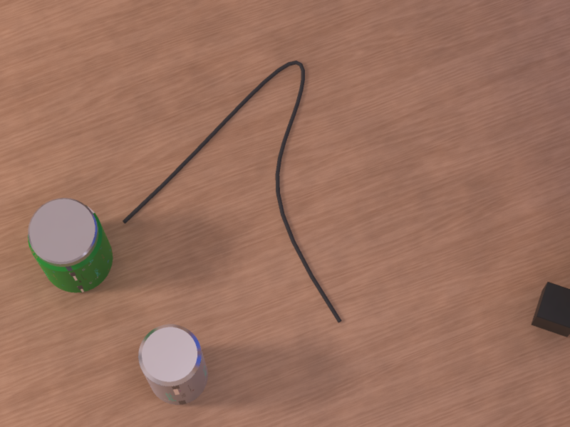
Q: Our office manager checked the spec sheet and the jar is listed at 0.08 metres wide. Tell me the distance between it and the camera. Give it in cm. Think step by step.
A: Real size = 8.0 cm (as stated)
Edges: (39, 264), (101, 225)
Size in pixels = sqrt((101 - 39)^2 + (264 - 225)^2) = 73 px
Focal length: about 1500 px
Depth = focal length * real size / size in pixels = 1500 * 8.0 / 73 = 164.4 cm
